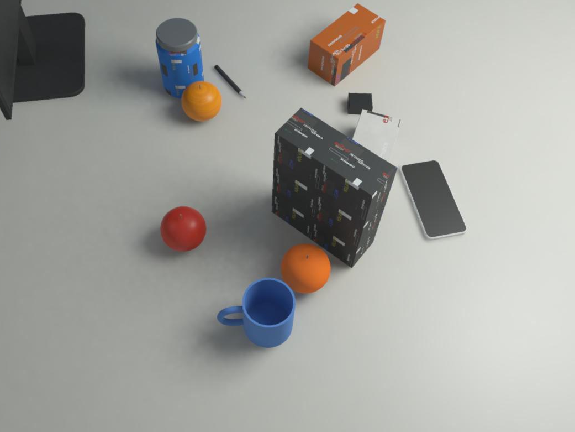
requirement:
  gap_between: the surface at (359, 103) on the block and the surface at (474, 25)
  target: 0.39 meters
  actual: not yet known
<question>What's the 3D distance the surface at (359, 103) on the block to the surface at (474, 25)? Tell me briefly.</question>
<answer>Approximately 0.344 meters.</answer>
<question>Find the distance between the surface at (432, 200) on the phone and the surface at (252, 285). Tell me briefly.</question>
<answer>Roughly 0.359 meters.</answer>
